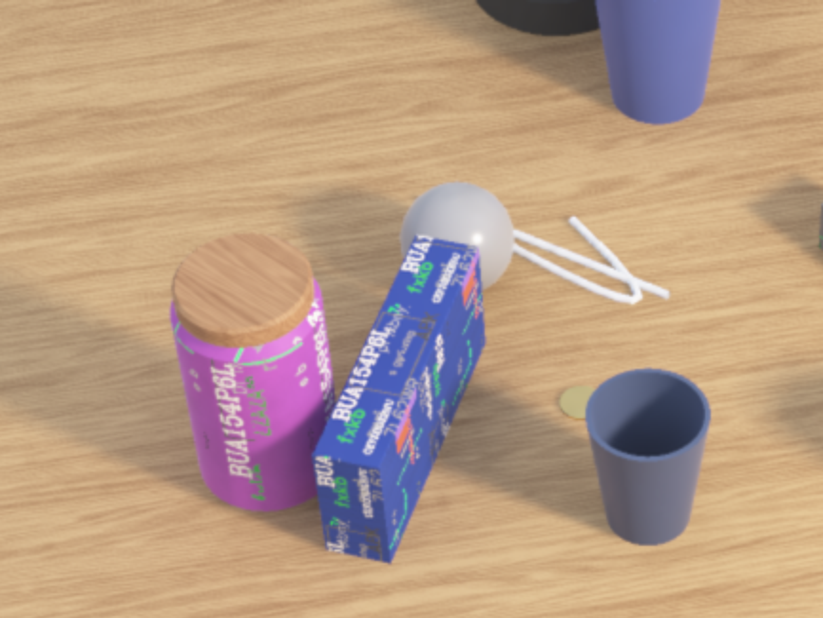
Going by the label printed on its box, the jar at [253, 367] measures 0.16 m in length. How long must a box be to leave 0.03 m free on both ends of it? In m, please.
0.22 m

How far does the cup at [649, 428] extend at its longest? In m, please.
Approx. 0.1 m

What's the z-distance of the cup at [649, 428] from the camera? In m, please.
Approx. 1.45 m

